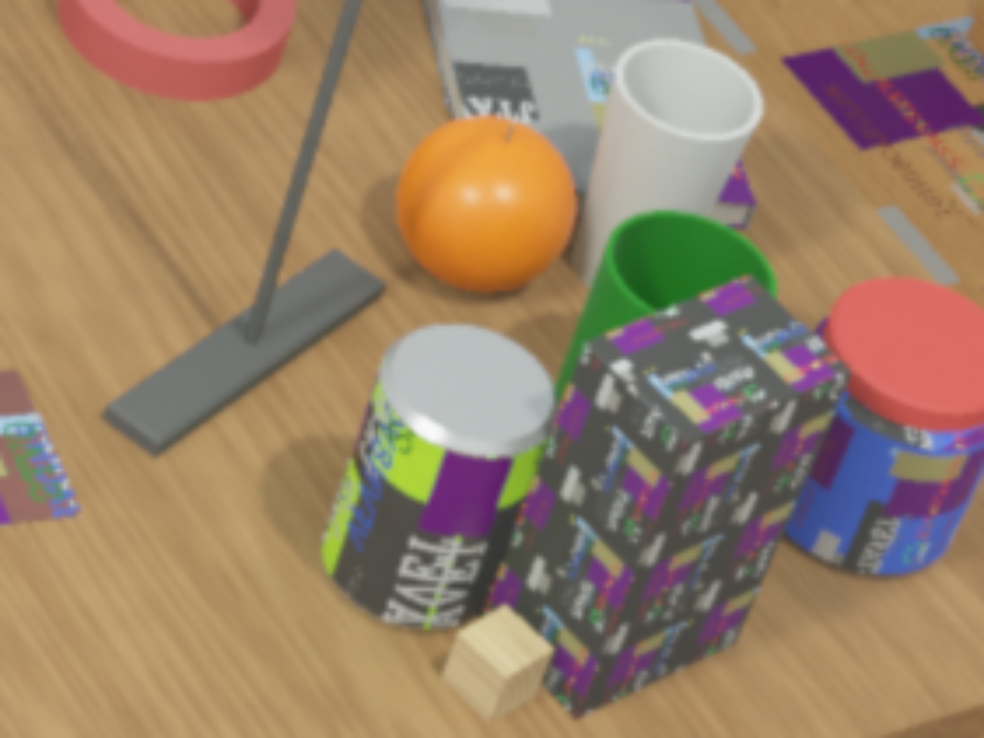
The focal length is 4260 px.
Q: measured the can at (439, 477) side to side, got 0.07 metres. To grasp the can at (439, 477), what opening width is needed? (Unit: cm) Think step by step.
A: Real size = 7.0 cm, as given
There's nothing to calculate: the width is 7.0 cm.
